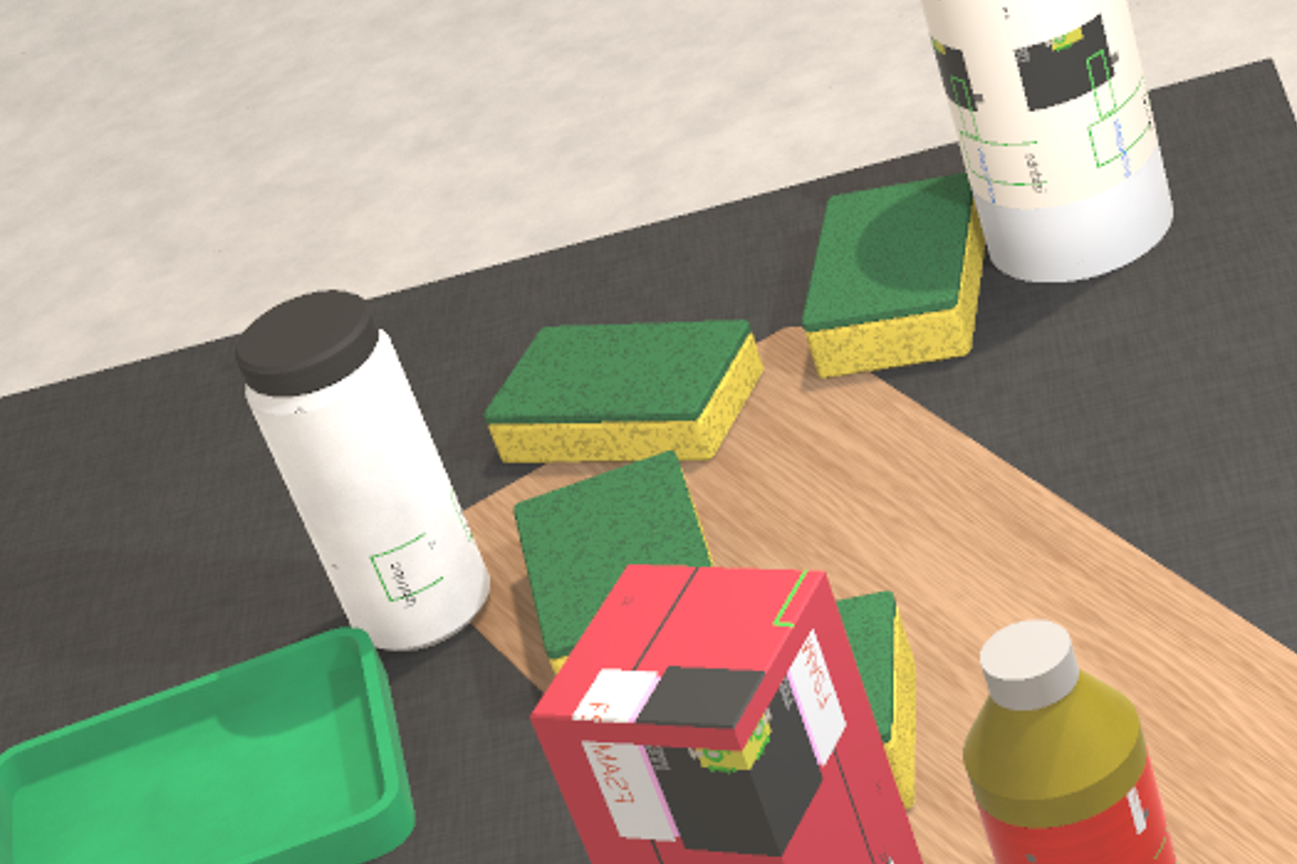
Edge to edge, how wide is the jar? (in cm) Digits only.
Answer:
6
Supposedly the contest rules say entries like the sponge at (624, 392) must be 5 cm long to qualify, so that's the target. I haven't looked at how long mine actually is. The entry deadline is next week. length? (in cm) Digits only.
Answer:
12
